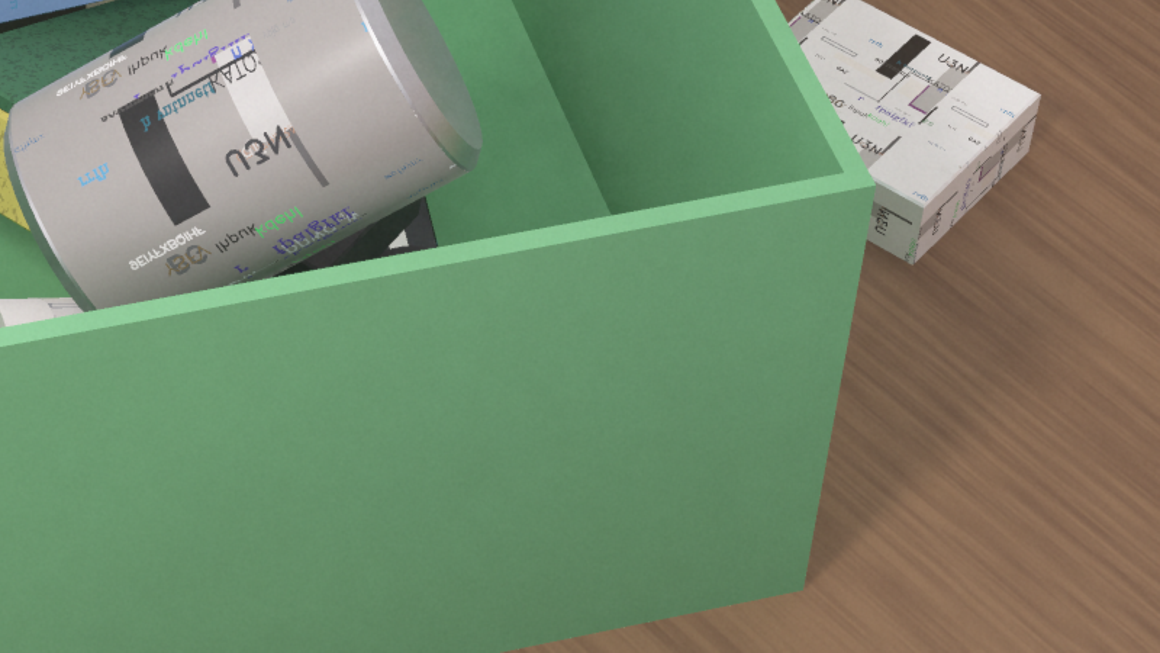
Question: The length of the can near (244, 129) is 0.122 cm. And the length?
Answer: That 0.122 cm doesn't fit this picture. I'd estimate 0.122 m.

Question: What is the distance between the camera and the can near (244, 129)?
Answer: 0.883 m

